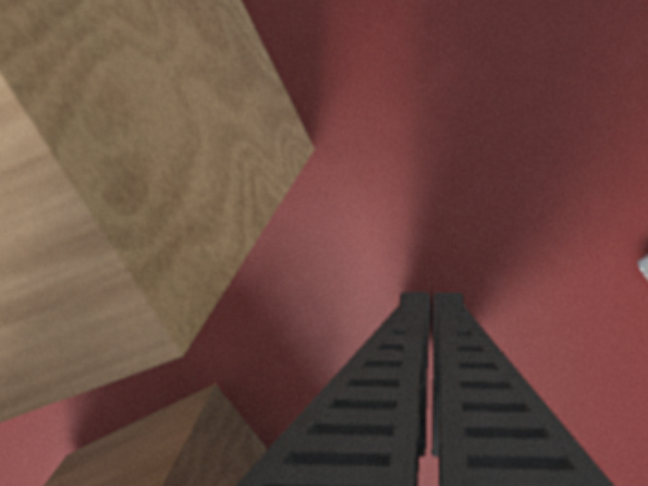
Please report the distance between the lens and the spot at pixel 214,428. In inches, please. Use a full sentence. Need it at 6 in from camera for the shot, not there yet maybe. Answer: The range from the camera to the spot at pixel 214,428 is 5.5 in.
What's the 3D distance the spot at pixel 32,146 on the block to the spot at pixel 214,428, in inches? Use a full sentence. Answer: Measured point to point, the spot at pixel 32,146 on the block and the spot at pixel 214,428 are 3.8 in apart.
